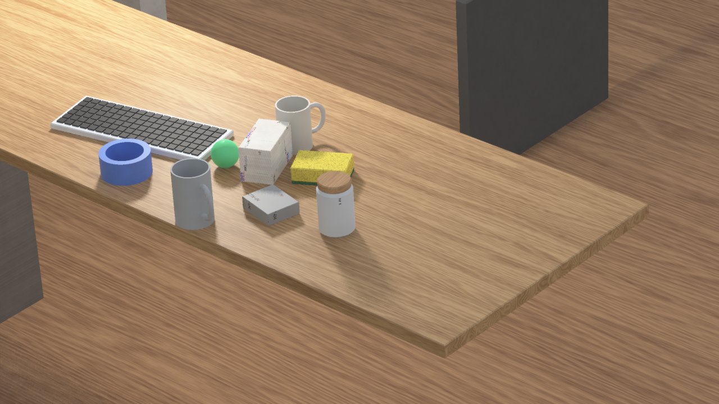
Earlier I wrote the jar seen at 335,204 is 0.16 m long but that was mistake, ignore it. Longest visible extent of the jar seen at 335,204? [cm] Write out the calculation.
Distance from the camera ≈ 501.4 cm
Edges: (333, 171), (337, 237)
Size in the image = √((337 − 333)² + (237 − 171)²) = 66 px
Focal length ≈ 2680 px
Real size = distance from the camera × size in the image ÷ focal length = 501.4 × 66 ÷ 2680 = 12.3 cm
